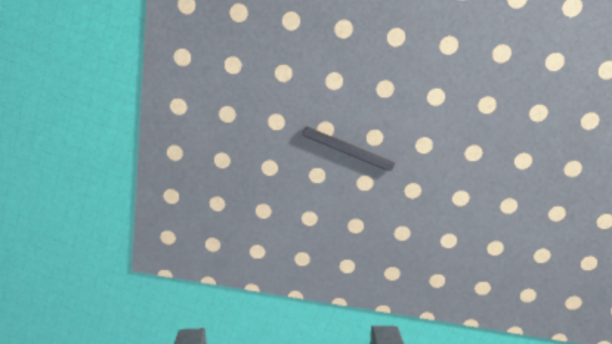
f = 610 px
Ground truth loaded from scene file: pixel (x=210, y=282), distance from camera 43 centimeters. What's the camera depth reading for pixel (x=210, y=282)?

43 centimeters

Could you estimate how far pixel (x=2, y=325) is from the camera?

roughly 45.2 centimeters

